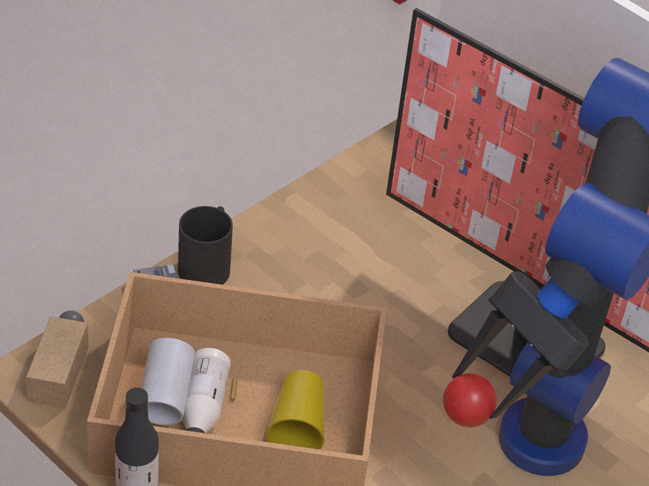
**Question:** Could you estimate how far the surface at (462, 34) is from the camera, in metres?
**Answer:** 2.34

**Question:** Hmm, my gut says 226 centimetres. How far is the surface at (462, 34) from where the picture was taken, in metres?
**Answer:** 2.34

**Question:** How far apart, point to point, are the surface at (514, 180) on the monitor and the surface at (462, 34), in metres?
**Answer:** 0.24

